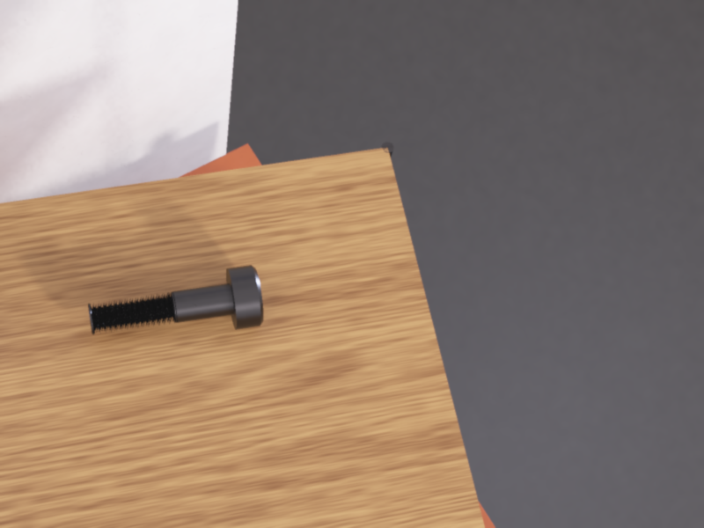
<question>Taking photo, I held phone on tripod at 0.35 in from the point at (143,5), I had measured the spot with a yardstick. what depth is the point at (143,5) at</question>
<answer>It looks closer to 51.4 in, so I'd double-check that 0.35 in.</answer>
